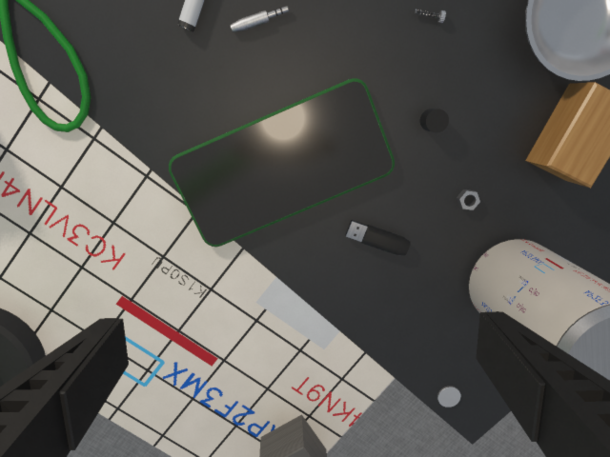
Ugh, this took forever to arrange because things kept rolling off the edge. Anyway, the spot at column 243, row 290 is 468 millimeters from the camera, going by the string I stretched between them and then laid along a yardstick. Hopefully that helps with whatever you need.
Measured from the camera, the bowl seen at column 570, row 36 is 415 millimeters away.
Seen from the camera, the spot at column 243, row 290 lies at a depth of 468 millimeters.
